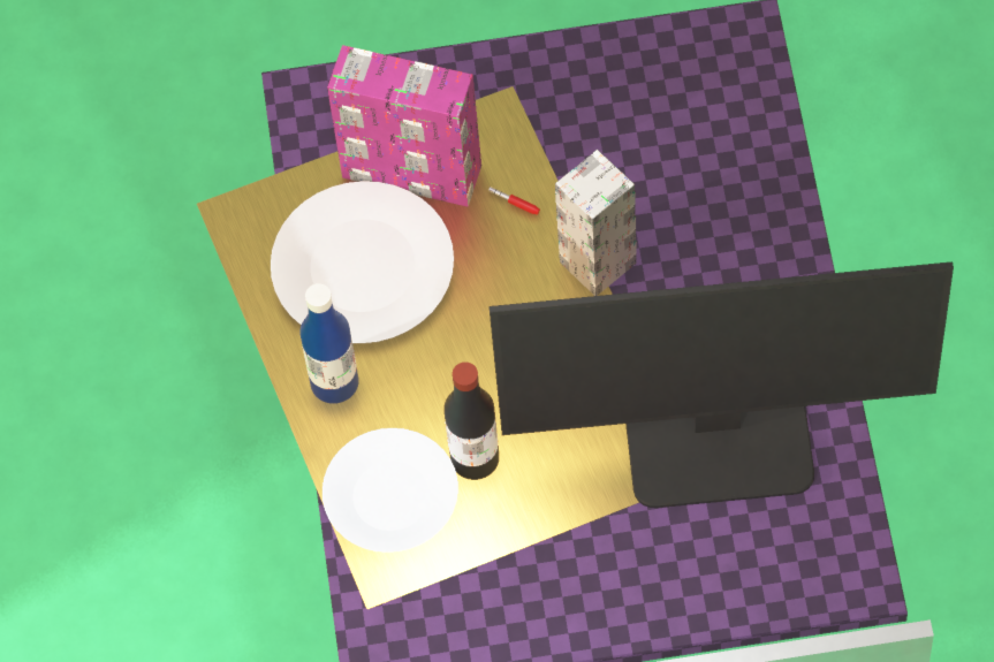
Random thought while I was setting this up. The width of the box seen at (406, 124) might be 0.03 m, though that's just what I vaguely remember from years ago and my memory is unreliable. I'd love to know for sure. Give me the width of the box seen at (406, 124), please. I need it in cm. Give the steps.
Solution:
Depth ≈ 451.0 cm
Edges: (330, 108), (478, 142)
Size in the image = √((478 - 330)² + (142 - 108)²) = 152 px
Focal length ≈ 3660 px
Actual size = depth × size in the image / focal length = 451.0 × 152 / 3660 = 18.7 cm
